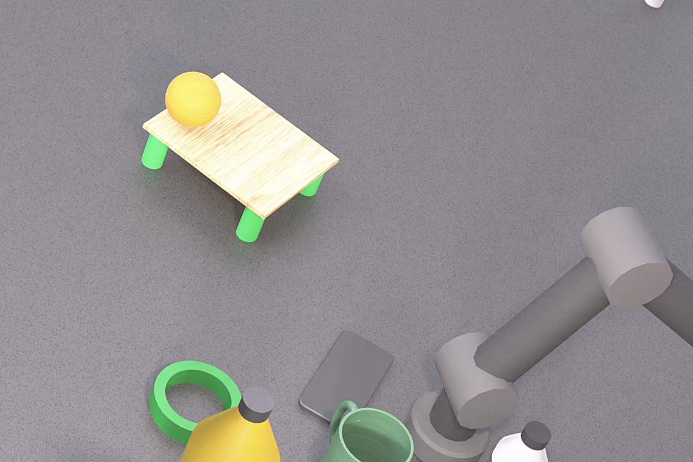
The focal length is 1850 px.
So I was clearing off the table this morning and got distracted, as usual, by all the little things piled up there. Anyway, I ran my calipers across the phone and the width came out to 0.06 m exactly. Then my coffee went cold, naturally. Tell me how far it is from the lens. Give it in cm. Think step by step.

Real size = 6.0 cm (as stated)
Edges: (320, 365), (372, 396)
Apparent size = sqrt((372 - 320)**2 + (396 - 365)**2) = 61 px
Distance from the camera = focal length * real size / apparent size = 1850 * 6.0 / 61 = 182.0 cm
